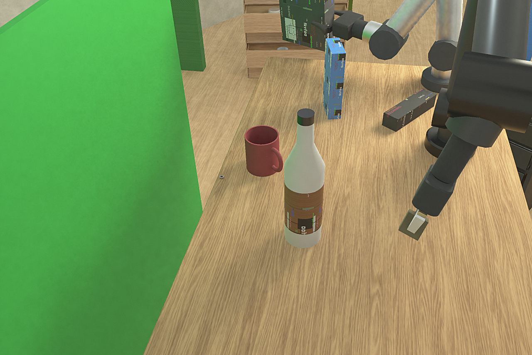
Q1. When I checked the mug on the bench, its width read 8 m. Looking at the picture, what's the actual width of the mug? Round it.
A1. About 8 cm, going by the photo. Is 8 m a typo?

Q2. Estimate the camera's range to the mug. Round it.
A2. 115 cm

